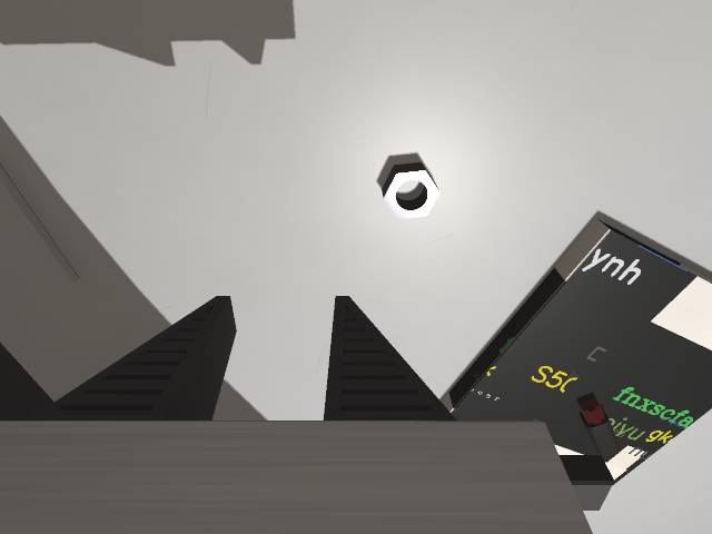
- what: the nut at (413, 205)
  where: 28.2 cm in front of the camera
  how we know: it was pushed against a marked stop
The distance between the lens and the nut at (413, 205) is 28.2 cm.
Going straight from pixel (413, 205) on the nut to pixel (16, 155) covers 24.1 cm.
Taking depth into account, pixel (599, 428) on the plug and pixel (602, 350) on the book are 7 cm apart.
